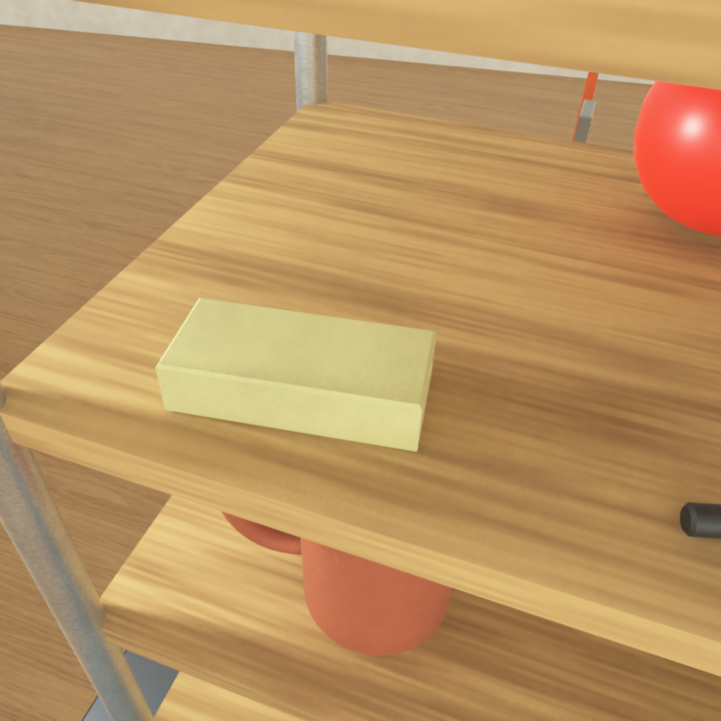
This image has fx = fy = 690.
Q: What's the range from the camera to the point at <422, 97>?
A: 3279 mm
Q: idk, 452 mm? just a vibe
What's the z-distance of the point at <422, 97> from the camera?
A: 3279 mm
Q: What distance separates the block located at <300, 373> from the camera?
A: 192 mm
